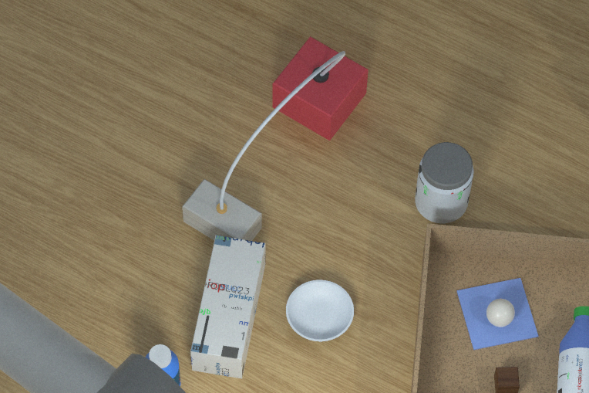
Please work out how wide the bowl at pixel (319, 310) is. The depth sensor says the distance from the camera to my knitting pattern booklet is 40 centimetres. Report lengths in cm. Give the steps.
Distance ≈ 287.1 cm
Edge pixels: (286, 310), (353, 310)
Size in pixels = 353 − 286 = 67 px
Focal length ≈ 2020 px
Actual size = distance × size in pixels / focal length = 287.1 × 67 / 2020 = 9.5 cm
